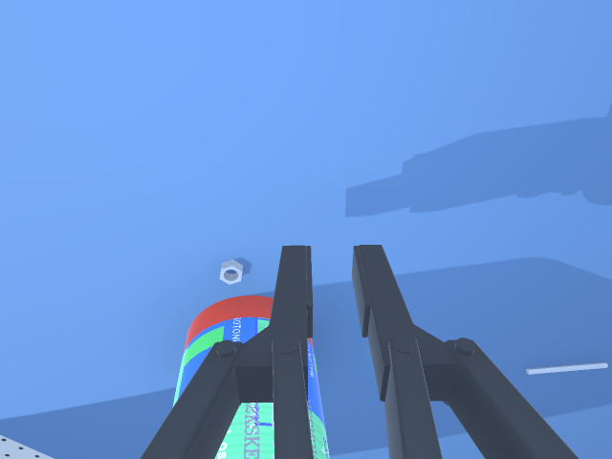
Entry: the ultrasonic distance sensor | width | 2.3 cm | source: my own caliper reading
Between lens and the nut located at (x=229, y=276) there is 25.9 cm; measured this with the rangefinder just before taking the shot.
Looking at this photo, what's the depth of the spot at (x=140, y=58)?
Around 18.9 cm.
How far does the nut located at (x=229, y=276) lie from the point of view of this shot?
25.9 cm.
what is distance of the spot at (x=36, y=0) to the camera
Around 17.3 cm.
